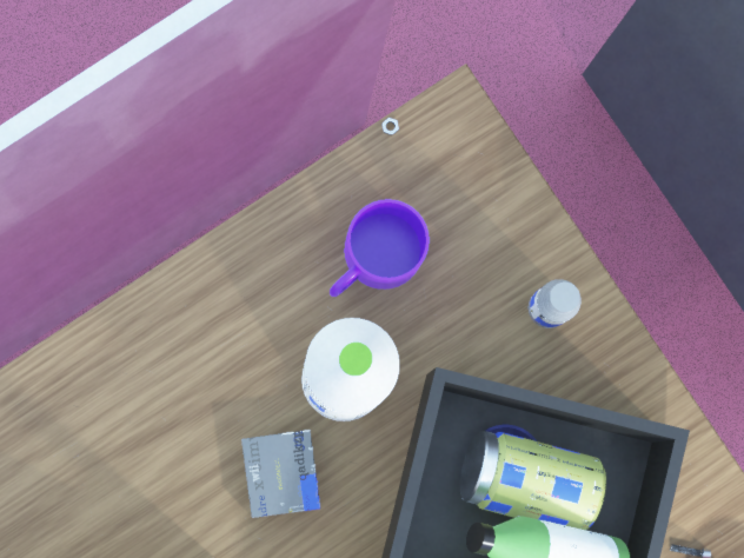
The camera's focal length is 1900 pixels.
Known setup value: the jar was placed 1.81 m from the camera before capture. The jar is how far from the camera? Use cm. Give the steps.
Depth ≈ 181.0 cm (from the question)
No estimate is needed, so the answer is 181.0 cm.
